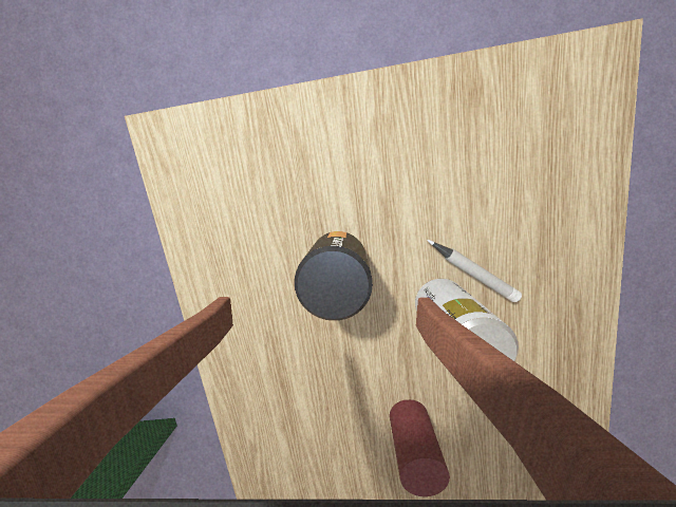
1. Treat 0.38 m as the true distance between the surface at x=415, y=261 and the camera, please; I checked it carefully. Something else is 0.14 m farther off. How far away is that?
0.52 m
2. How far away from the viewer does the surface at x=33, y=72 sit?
1.23 m
